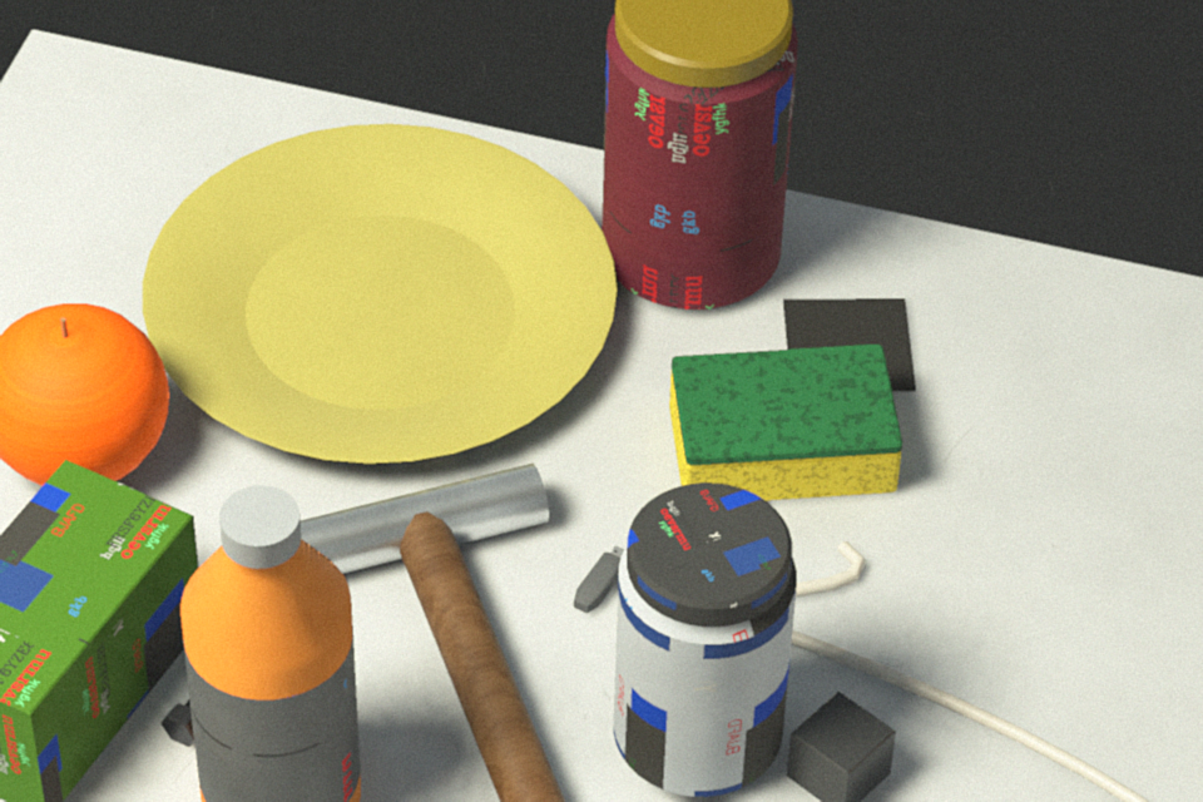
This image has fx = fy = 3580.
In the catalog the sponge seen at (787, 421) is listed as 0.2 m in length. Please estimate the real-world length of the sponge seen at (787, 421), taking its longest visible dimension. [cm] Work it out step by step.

Physical size ≈ 20.0 cm (your figure)
So the length is 20.0 cm.
